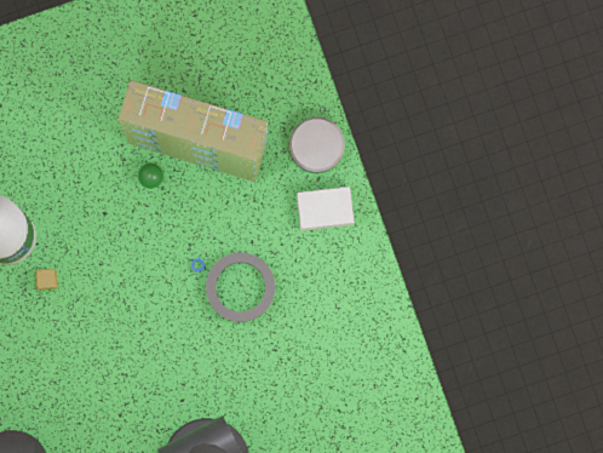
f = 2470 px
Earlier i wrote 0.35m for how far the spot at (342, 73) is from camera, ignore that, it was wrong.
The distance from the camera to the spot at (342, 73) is 4.71m.
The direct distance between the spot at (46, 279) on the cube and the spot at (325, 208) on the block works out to 0.44m.
